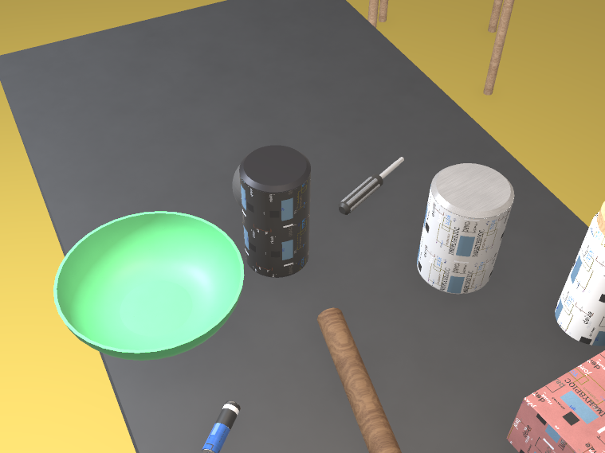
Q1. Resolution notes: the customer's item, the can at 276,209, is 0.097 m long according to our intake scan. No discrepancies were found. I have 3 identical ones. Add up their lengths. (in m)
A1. 0.291 m

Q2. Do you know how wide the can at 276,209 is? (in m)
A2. approx. 0.046 m

